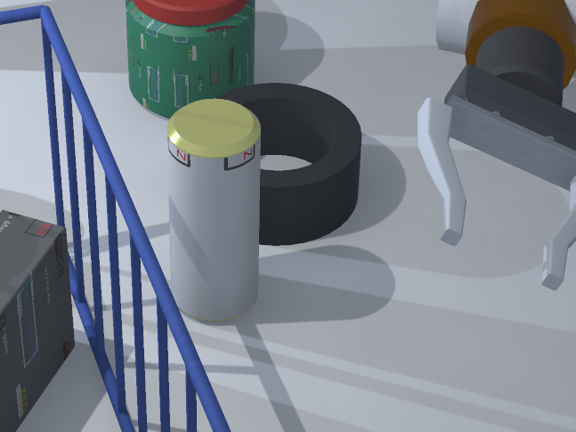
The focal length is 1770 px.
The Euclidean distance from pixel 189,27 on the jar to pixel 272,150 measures 100 millimeters.
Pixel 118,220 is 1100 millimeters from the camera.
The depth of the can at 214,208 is 972 millimeters.
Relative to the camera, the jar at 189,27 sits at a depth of 1128 millimeters.
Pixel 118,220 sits 1100 millimeters from the camera.
